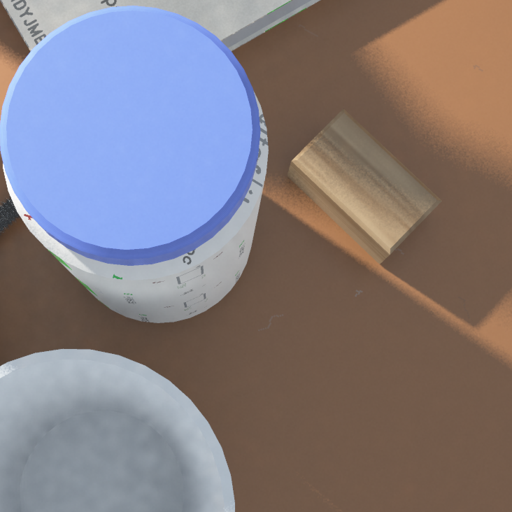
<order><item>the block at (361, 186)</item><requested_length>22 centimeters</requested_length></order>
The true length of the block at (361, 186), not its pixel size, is 4.7 centimeters.
